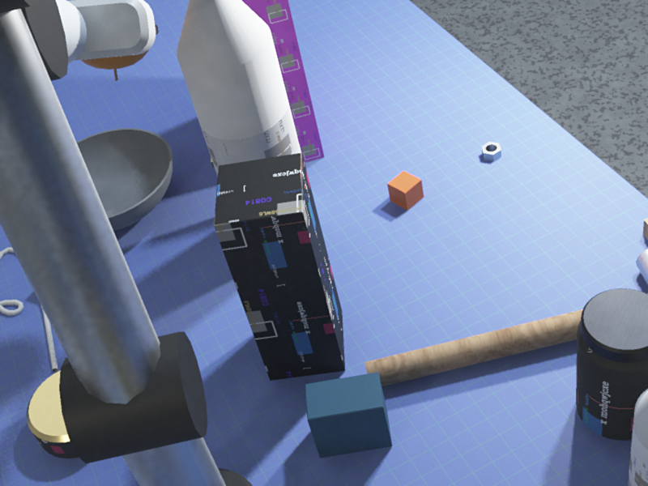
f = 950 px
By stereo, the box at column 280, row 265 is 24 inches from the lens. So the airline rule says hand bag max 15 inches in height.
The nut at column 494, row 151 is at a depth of 33 inches.
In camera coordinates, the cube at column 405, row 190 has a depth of 31 inches.
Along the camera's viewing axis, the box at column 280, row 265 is 24 inches out.
